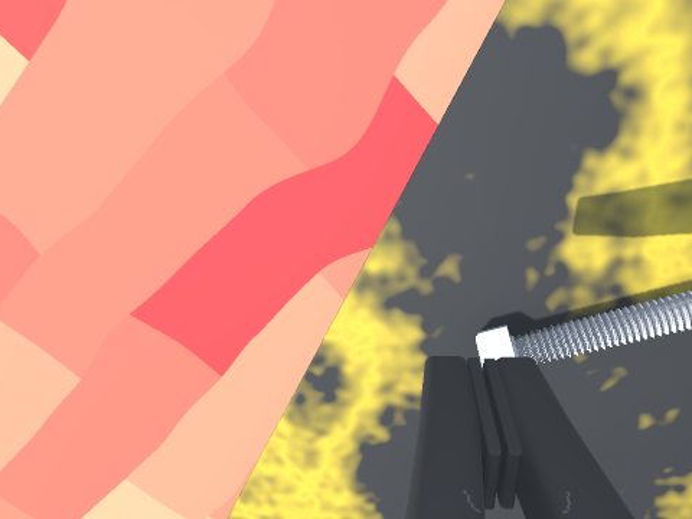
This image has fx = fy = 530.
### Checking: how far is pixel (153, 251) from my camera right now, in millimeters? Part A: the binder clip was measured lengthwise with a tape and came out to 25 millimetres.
190

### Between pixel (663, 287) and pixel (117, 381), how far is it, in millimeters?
206

